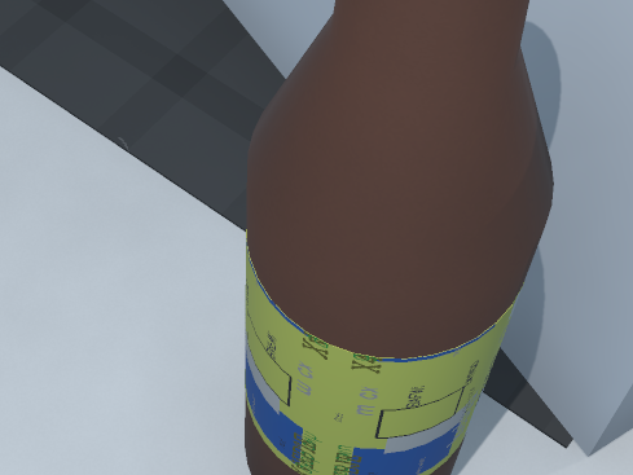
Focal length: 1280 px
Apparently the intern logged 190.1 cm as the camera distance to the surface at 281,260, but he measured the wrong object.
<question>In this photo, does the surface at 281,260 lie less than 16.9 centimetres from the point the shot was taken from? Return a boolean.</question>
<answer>False</answer>
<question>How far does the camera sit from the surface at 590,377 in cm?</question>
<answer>About 34.4 centimetres.</answer>
